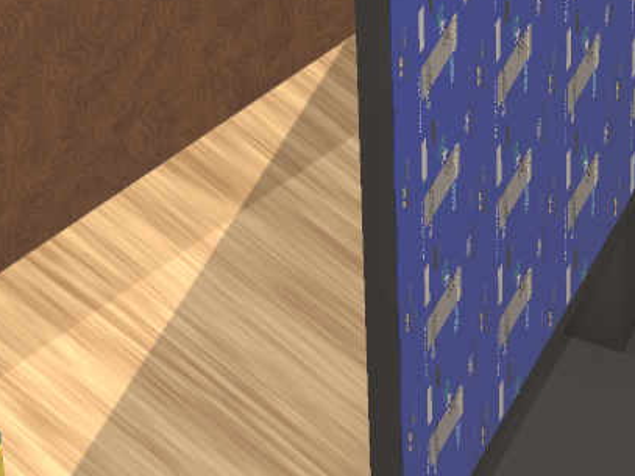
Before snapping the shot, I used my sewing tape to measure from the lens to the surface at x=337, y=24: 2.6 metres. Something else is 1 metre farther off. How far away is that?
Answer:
3.6 metres
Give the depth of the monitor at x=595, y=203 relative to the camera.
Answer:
1.96 metres
